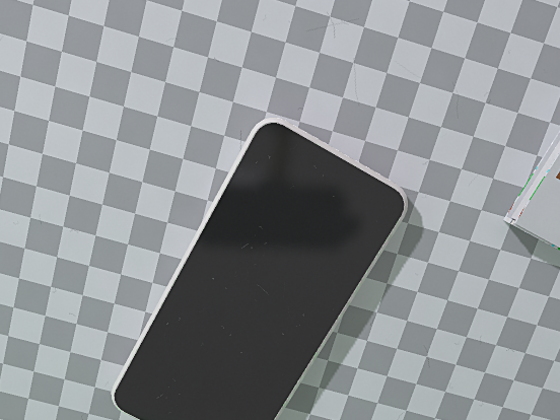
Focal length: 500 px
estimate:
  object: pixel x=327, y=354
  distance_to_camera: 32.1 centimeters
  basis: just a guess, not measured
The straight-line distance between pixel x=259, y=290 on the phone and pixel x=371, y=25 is 12.1 centimeters.
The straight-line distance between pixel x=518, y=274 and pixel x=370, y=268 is 6.9 centimeters.
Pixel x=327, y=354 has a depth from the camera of 23.3 centimeters.
